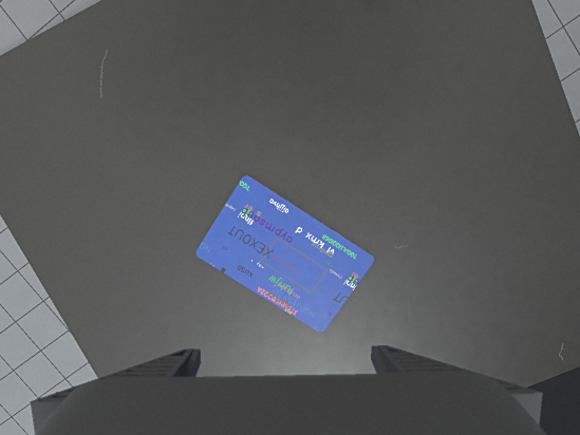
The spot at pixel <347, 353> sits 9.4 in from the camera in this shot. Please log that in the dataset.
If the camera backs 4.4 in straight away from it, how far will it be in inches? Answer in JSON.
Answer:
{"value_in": 13.8}
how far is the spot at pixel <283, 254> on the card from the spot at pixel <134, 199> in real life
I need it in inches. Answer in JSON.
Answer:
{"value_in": 3.4}
